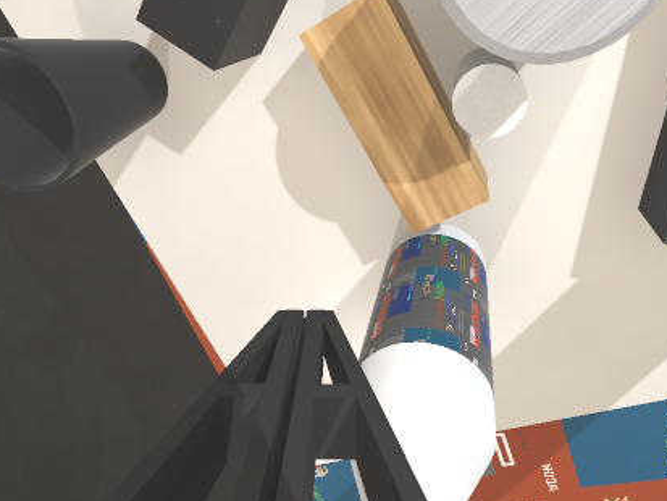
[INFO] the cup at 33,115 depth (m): 0.279
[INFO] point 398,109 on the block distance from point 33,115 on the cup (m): 0.187
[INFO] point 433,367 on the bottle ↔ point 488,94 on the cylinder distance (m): 0.112
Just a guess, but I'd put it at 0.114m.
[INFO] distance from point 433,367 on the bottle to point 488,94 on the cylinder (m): 0.112
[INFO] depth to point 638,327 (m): 0.312
